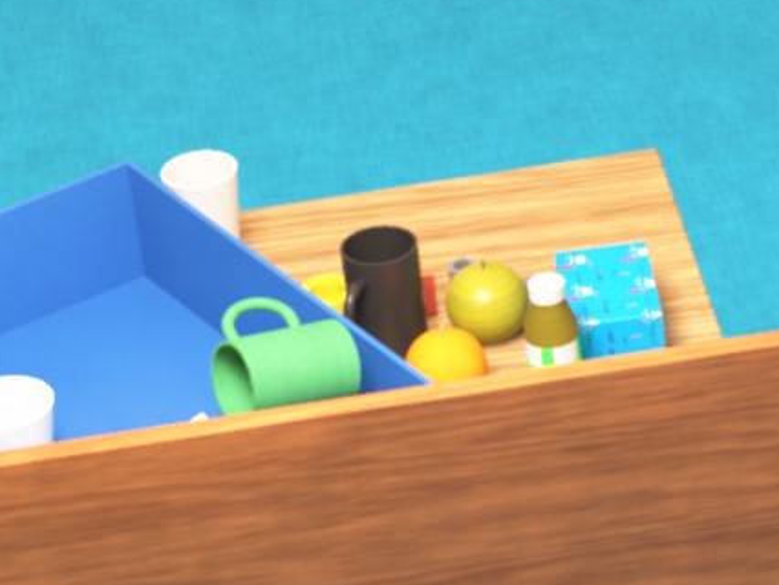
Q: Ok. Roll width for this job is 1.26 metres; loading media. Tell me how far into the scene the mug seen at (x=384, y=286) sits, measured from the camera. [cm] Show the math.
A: True size ≈ 10.8 cm
Edge pixels: (381, 225), (385, 346)
Size in pixels = √((385 - 381)² + (346 - 225)²) = 121 px
Focal length ≈ 4620 px
Distance from the camera = focal length · true size / size in pixels = 4620 · 10.8 / 121 = 412.4 cm
